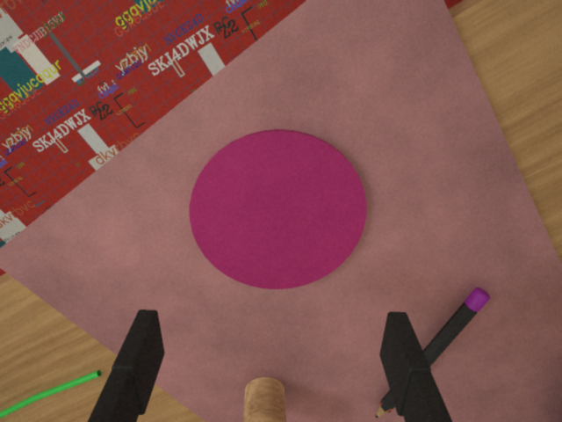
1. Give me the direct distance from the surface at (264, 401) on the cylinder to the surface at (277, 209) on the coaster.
A straight line from the surface at (264, 401) on the cylinder to the surface at (277, 209) on the coaster would be 138 millimetres long.
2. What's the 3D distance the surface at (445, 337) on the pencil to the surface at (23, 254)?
The distance from the surface at (445, 337) on the pencil to the surface at (23, 254) is 271 millimetres.
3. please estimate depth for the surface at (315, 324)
The depth of the surface at (315, 324) is 254 millimetres.
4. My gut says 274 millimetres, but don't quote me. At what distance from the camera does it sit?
The camera is separated from the surface at (315, 324) by 254 millimetres.
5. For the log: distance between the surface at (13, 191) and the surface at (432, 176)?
Taking depth into account, the surface at (13, 191) and the surface at (432, 176) are 1185 millimetres apart.
